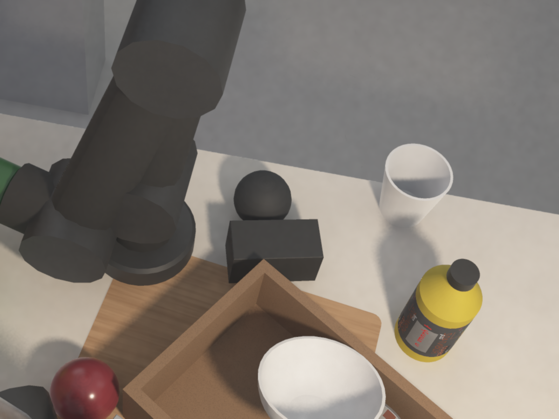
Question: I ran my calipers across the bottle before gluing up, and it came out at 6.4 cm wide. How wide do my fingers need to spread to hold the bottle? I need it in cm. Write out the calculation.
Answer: True size ≈ 6.4 cm (your figure)
There's nothing to calculate: the width is 6.4 cm.
